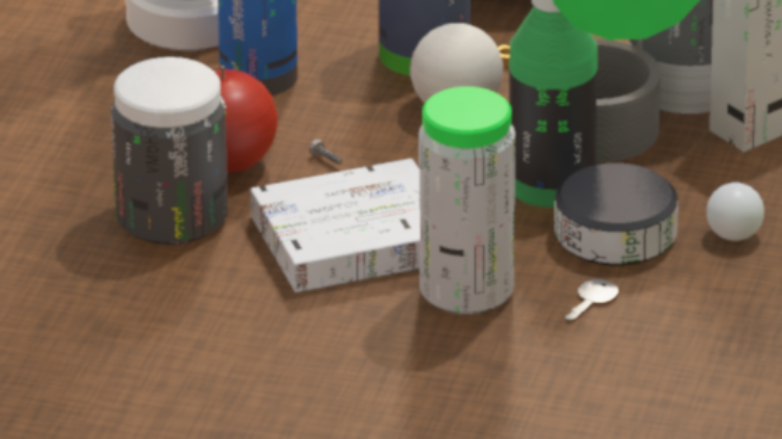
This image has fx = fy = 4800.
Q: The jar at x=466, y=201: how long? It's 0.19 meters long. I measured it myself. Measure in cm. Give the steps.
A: Physical size ≈ 19.0 cm (as stated)
So the length is 19.0 cm.
